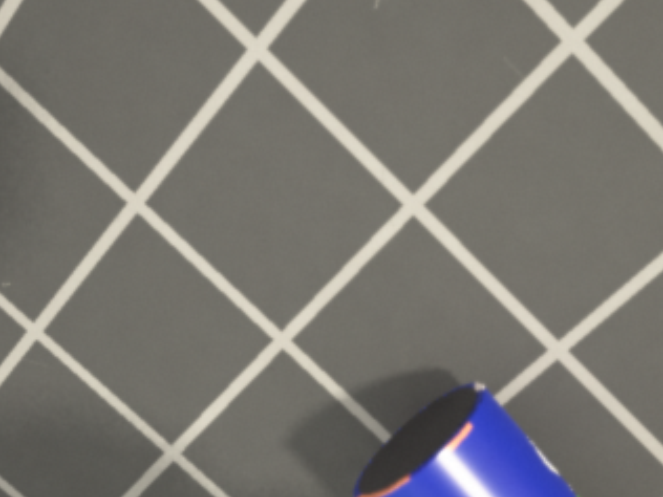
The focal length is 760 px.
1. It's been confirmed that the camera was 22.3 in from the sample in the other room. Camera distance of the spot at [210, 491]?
It's about 5.5 in away.
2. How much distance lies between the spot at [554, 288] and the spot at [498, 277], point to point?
Straight line: 0.3 in.
